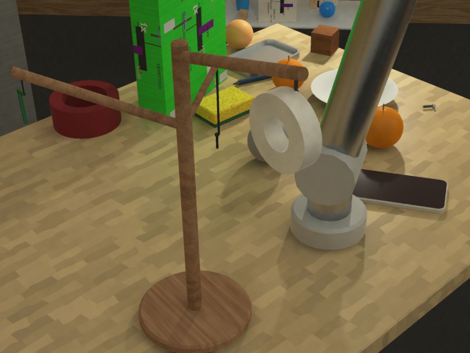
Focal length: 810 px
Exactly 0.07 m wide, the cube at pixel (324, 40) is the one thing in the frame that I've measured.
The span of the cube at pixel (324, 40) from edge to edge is 0.07 m.
